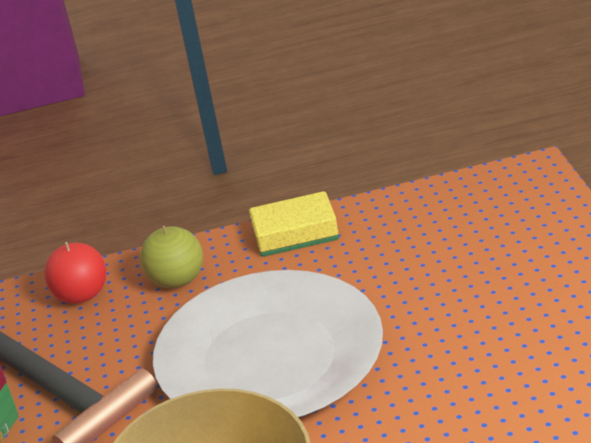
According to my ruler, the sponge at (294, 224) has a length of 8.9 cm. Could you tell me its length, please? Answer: Using the given value, 8.9 cm.
